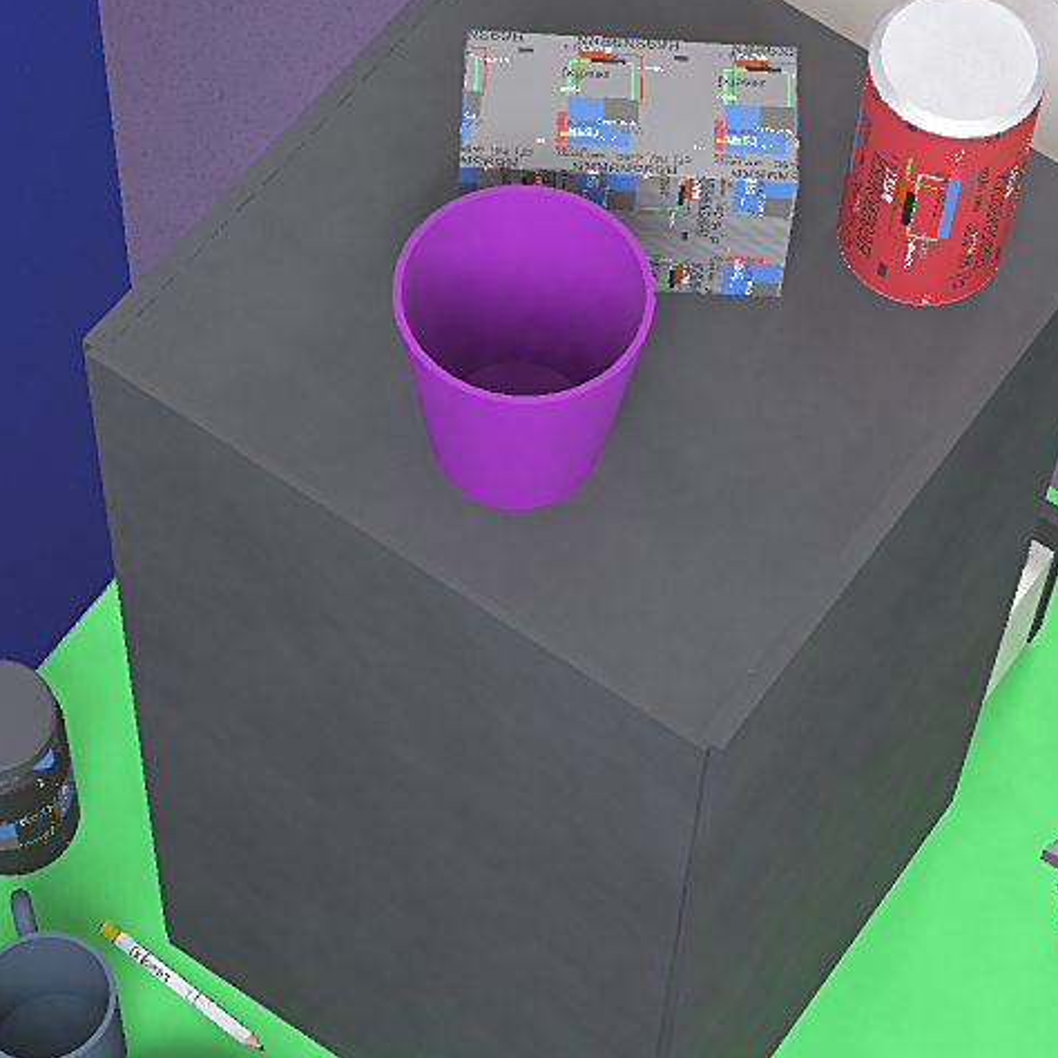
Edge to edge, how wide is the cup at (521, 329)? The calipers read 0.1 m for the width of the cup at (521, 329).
0.1 m

